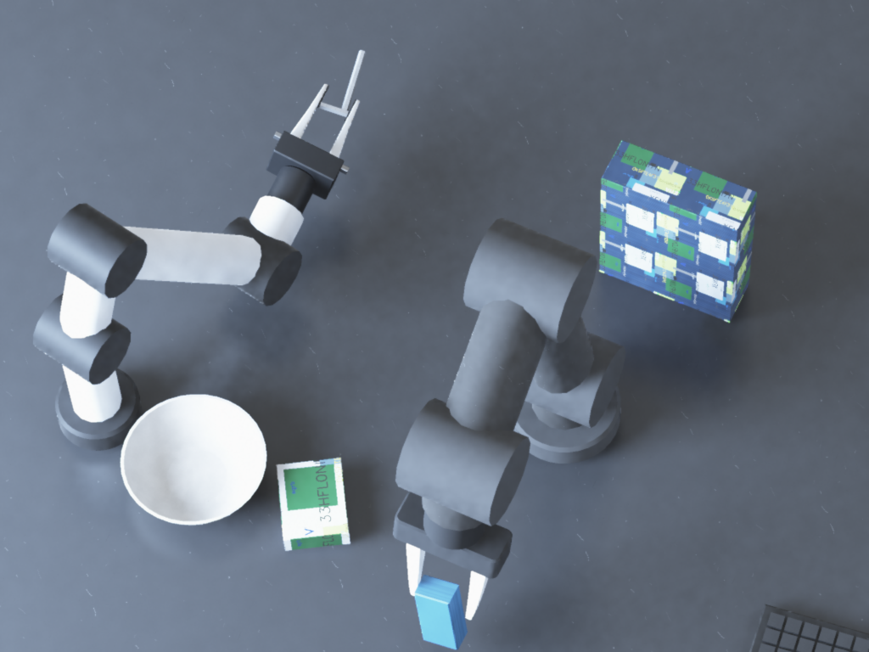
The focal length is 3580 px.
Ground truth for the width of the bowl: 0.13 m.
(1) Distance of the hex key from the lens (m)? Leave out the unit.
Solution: 3.39
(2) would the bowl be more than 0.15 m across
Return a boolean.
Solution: False
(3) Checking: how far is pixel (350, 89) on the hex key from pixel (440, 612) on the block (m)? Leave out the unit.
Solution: 0.56
